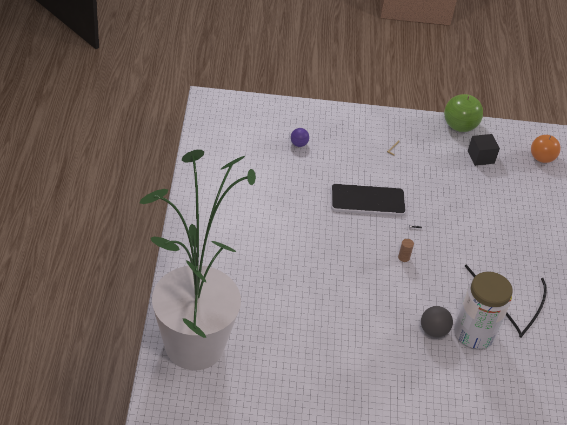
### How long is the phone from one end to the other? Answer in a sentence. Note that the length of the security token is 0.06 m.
The span of the phone along its longest direction is 0.15 m.

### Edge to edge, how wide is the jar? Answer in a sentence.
The physical width of the jar comes out to 0.07 m.

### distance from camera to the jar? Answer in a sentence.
Seen from the camera, the jar lies at a depth of 1.74 m.

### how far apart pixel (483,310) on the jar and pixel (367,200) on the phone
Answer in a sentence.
The direct distance between pixel (483,310) on the jar and pixel (367,200) on the phone works out to 0.4 m.

